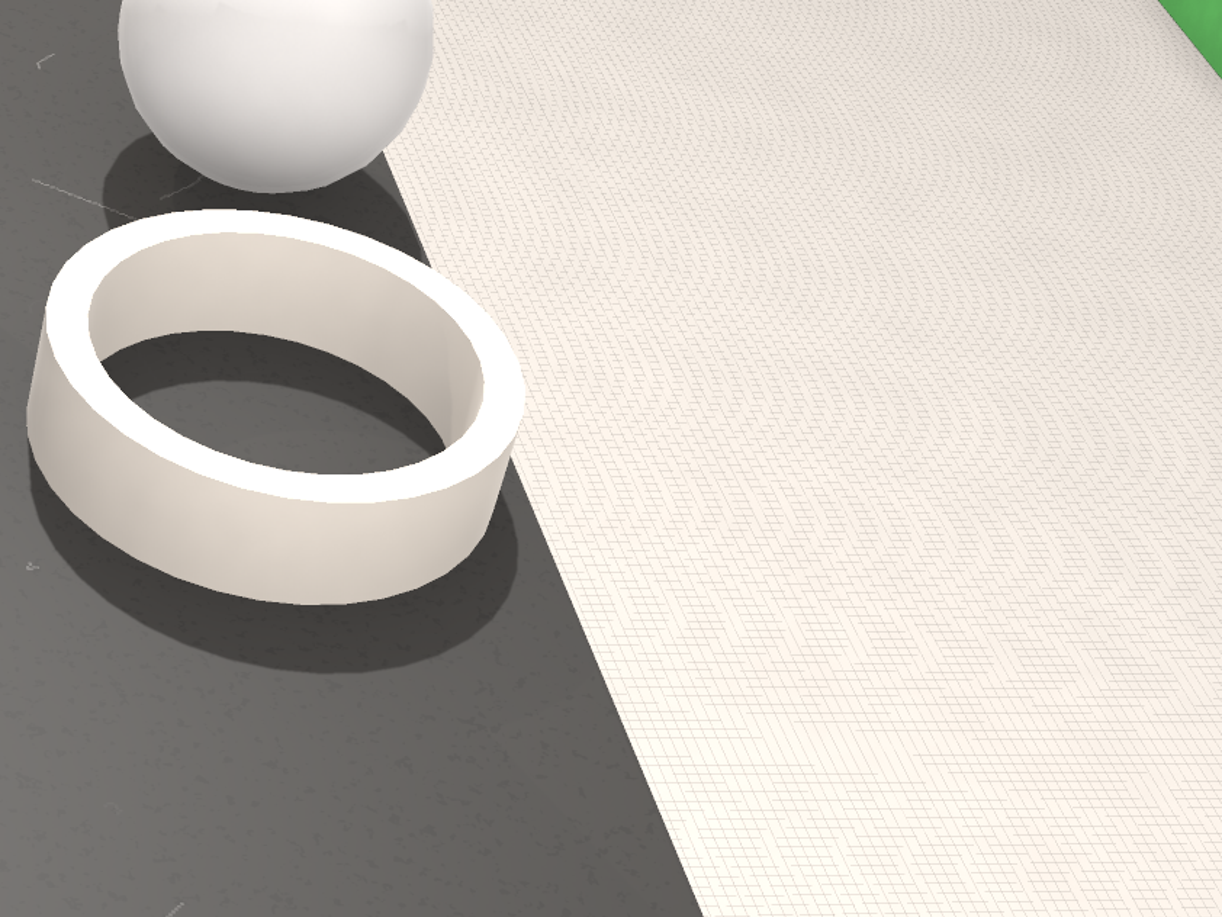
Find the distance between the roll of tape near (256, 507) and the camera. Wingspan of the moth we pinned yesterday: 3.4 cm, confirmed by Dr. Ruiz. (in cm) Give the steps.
True span ≈ 8.9 cm
Edges: (41, 336), (502, 478)
Span in the image = √((502 − 41)² + (478 − 336)²) = 482 px
Focal length ≈ 3100 px
Distance from the camera = focal length × true span / span in the image = 3100 × 8.9 / 482 = 57.2 cm
